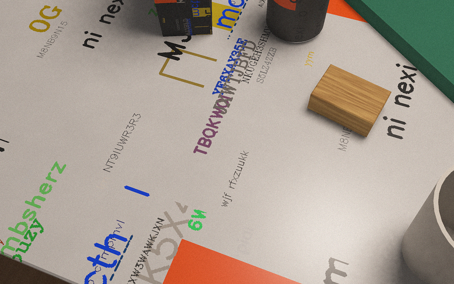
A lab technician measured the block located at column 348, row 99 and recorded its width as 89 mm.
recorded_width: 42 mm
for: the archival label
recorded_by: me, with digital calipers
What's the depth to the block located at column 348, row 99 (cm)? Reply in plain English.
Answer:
55.9 centimetres from the camera.
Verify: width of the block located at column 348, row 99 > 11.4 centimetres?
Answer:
No
